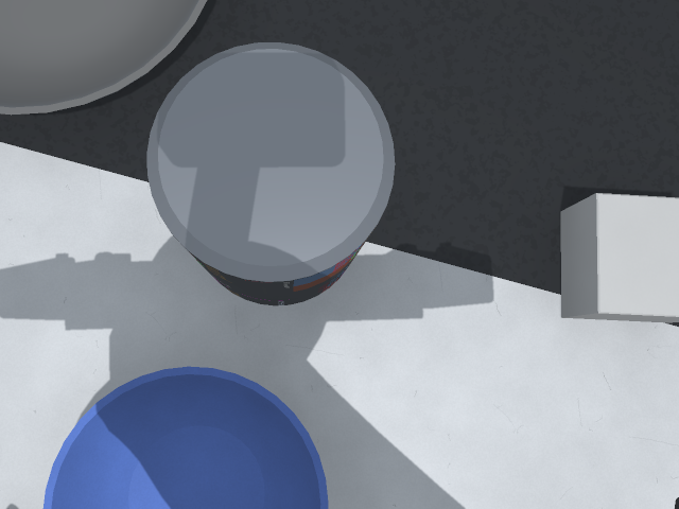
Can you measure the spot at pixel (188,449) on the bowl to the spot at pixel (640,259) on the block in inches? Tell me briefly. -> Somewhere around 8 in.
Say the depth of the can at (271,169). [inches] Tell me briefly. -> Approximately 7.8 in.
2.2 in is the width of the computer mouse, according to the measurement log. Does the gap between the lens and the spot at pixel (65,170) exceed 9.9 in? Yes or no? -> yes
